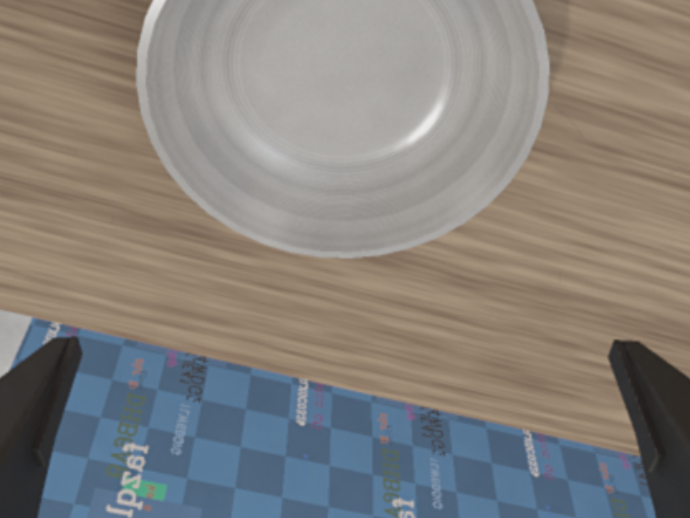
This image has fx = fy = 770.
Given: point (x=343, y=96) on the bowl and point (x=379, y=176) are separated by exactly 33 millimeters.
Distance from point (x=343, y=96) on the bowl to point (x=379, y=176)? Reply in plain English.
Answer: 33 millimeters
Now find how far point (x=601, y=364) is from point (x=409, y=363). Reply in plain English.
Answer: Straight line: 87 millimeters.
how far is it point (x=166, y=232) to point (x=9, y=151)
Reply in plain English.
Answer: Straight line: 65 millimeters.
